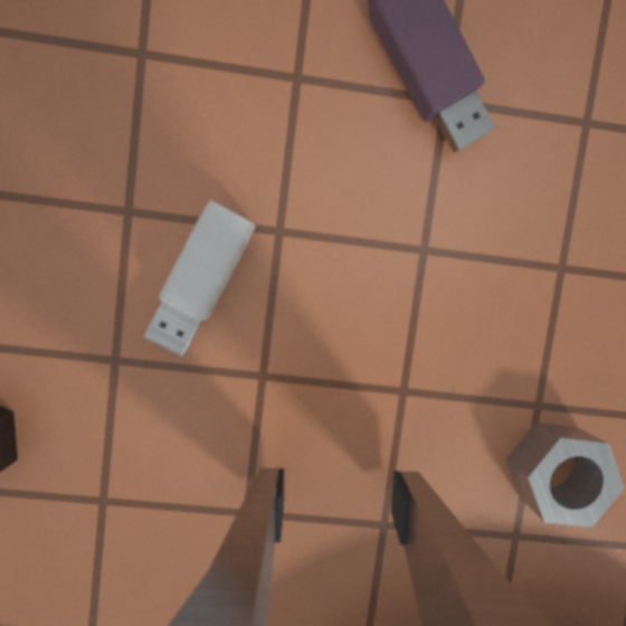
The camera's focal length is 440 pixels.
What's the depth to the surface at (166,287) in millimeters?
121
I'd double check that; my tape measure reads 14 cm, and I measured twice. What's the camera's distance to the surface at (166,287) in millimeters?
140
